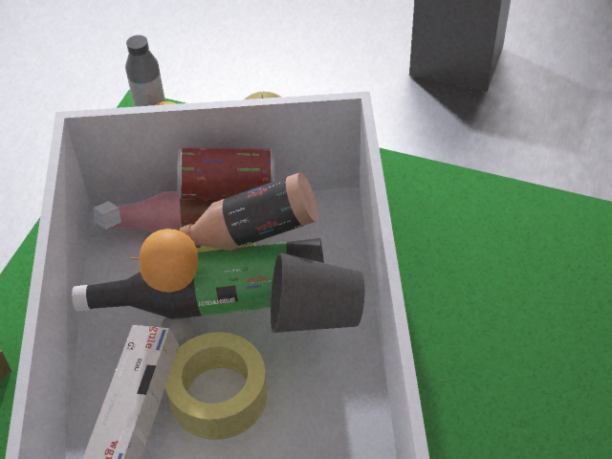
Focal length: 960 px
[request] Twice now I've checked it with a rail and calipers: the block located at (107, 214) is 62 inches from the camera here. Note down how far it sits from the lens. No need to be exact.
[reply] 62 inches
